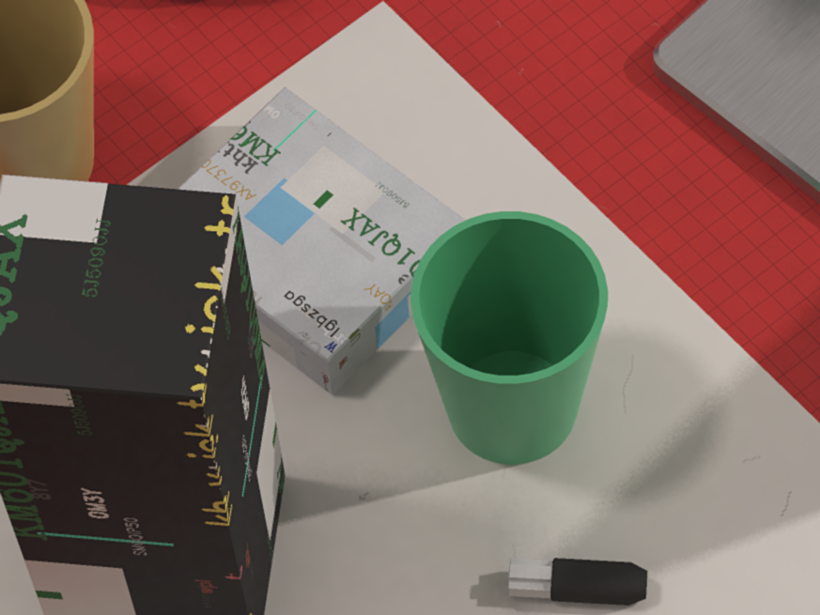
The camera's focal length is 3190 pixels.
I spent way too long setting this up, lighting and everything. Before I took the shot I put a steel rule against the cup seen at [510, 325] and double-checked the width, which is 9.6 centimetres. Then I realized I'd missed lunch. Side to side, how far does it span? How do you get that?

Physical span = 9.6 cm, as given
So the width is 9.6 cm.
